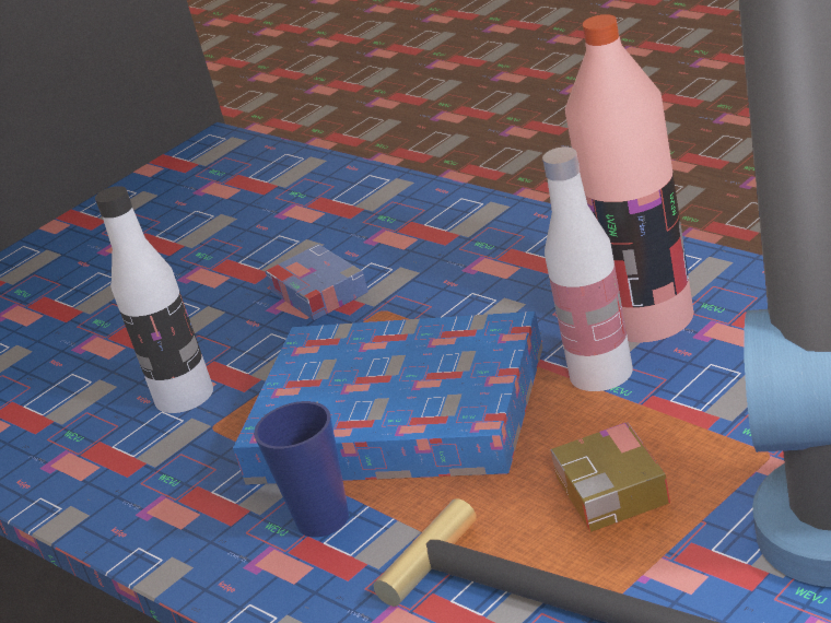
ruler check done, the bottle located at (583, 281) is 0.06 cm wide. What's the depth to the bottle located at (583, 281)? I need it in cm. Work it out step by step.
0.06 cm can't be right, so I'll go by the picture.
Physical size: about 5.9 cm
Edge pixels: (548, 275), (614, 262)
Apparent size = sqrt((614 - 548)^2 + (275 - 262)^2) = 67 px
Focal length: about 1680 px
Distance from the camera = focal length * physical size / apparent size = 1680 * 5.9 / 67 = 147.9 cm
